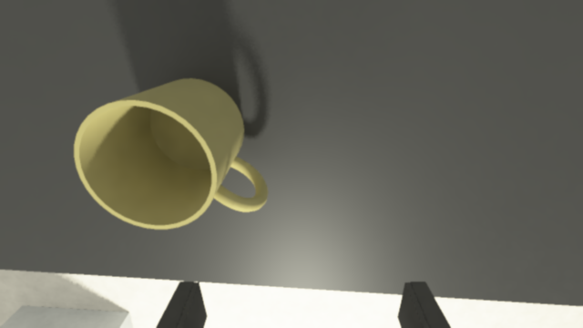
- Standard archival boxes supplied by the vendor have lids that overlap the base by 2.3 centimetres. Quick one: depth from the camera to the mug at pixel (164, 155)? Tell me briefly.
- 26.2 centimetres, roughly.
